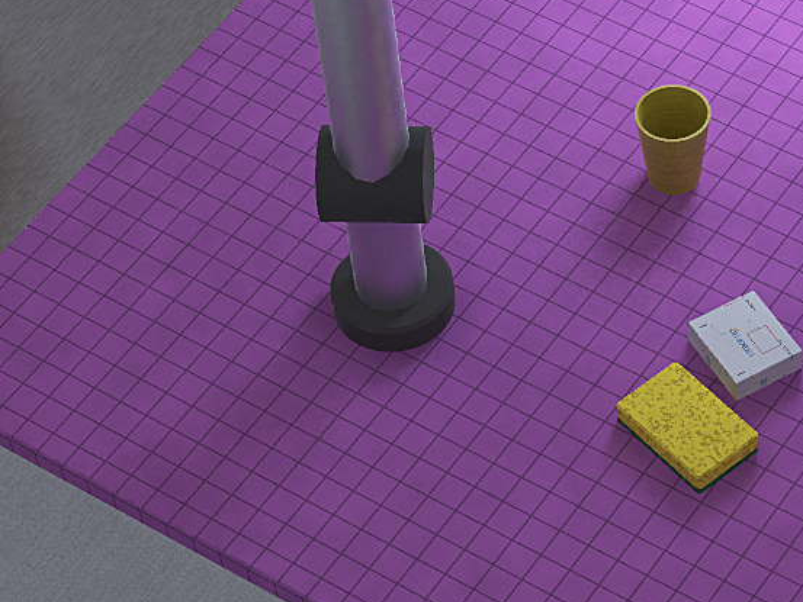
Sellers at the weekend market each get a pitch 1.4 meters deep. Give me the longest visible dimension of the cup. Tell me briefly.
Around 0.1 meters, longest side.
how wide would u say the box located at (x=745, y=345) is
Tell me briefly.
roughly 0.08 meters
